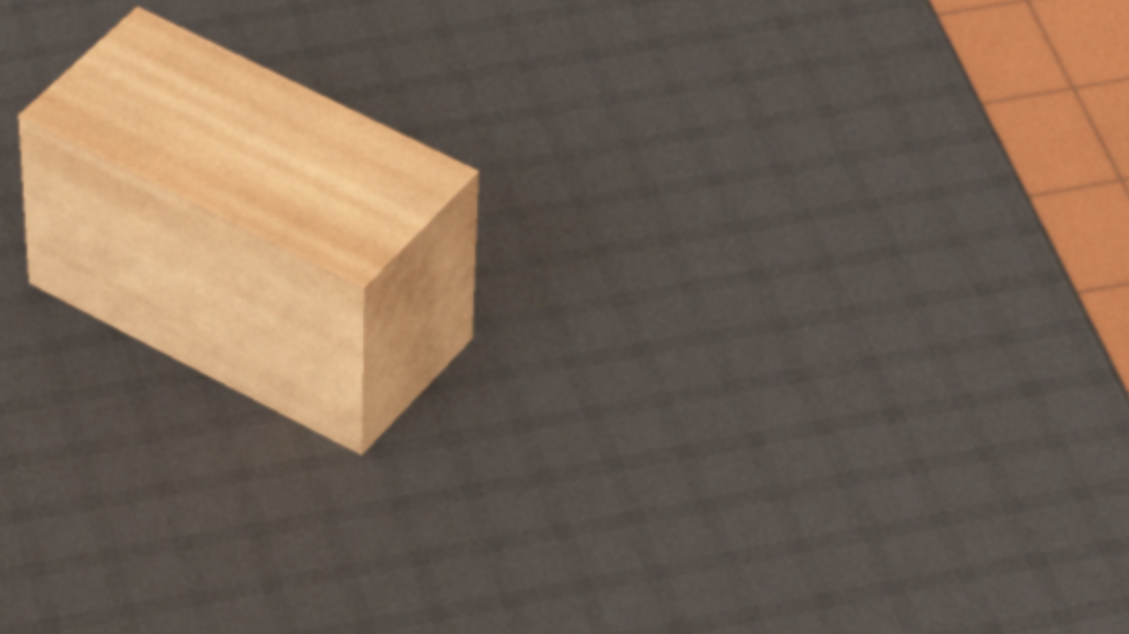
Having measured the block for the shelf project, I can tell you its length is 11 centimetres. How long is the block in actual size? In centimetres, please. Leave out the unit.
11
